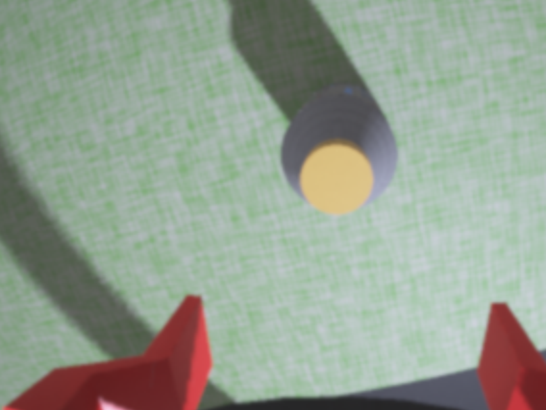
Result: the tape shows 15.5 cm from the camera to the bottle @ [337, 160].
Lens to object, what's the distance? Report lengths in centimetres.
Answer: 15.5
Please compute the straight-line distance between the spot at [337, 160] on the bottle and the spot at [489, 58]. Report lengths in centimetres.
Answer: 15
